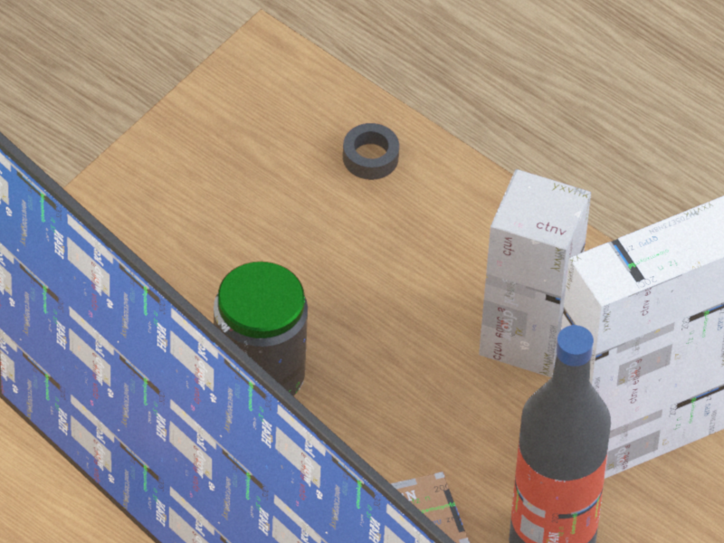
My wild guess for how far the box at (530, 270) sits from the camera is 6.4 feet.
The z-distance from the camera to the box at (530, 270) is 14.6 feet.
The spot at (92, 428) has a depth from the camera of 14 feet.
